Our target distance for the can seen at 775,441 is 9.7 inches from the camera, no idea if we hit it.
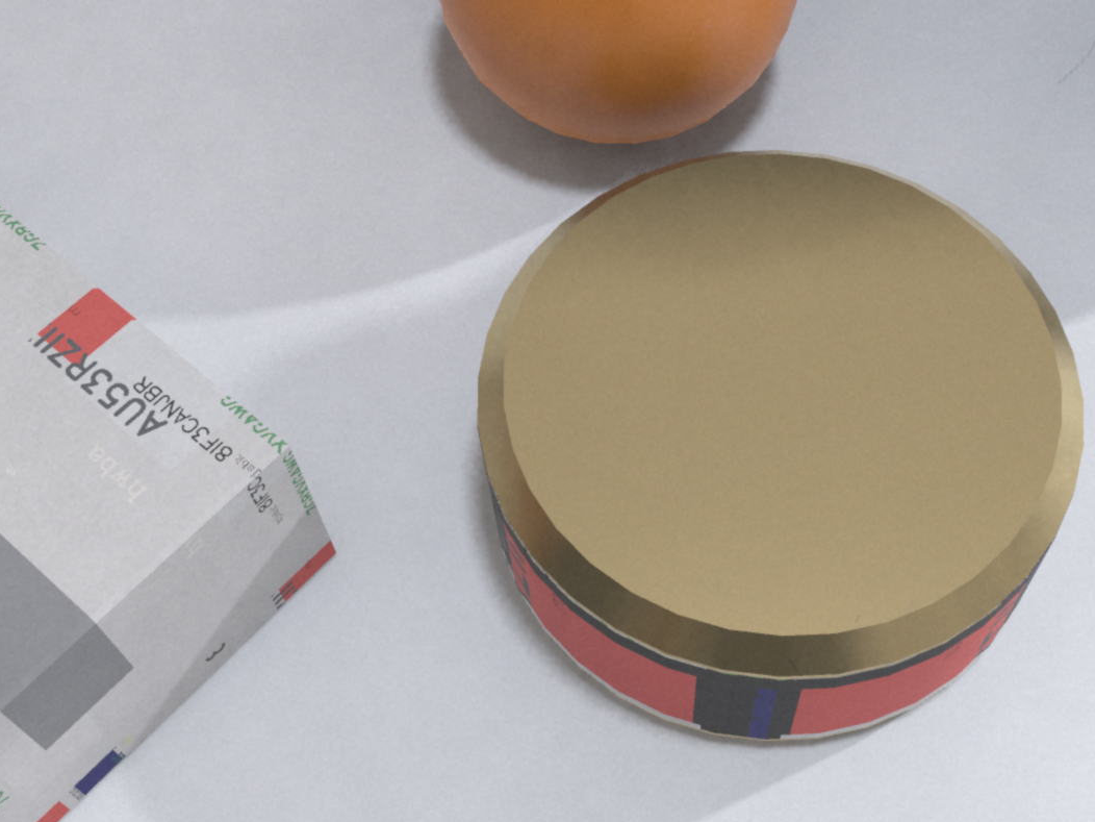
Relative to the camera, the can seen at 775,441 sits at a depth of 8 inches.
